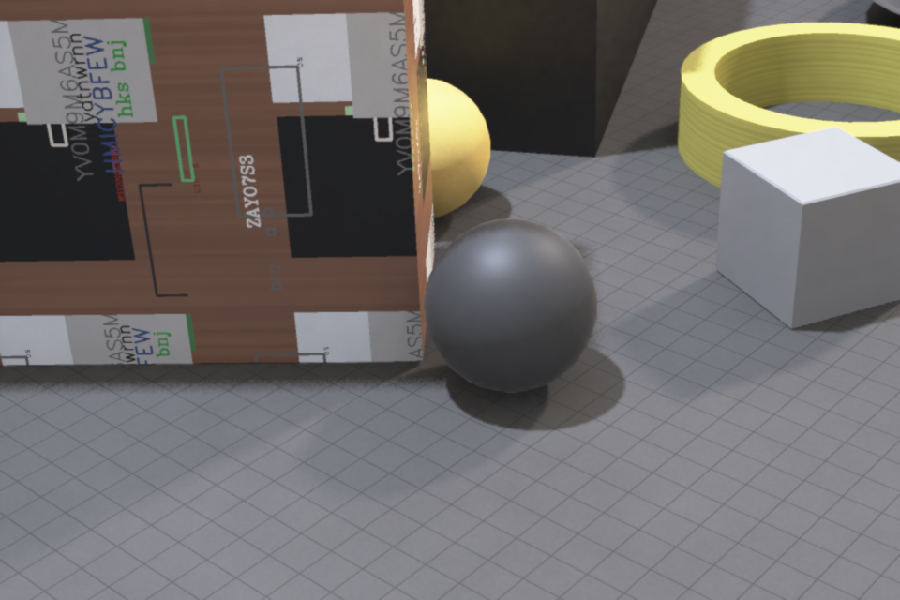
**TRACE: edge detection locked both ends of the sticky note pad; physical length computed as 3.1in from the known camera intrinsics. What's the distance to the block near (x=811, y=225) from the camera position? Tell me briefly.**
13.6in.

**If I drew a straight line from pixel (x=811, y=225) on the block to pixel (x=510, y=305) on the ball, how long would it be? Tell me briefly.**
They're about 3.2in apart.

